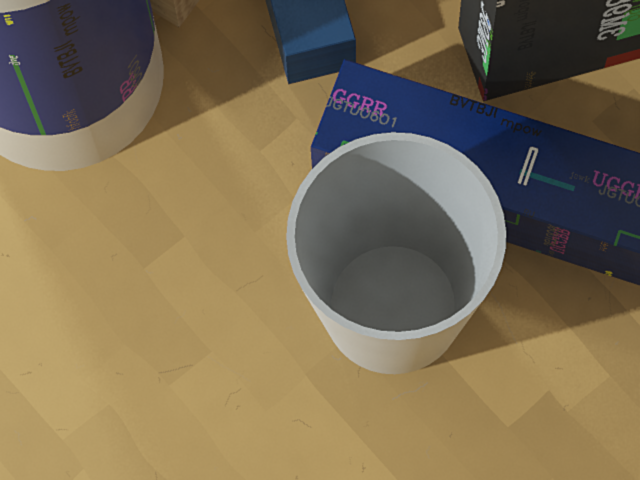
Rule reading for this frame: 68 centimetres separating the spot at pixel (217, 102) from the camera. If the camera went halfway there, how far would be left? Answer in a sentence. That comes to 34 centimetres.
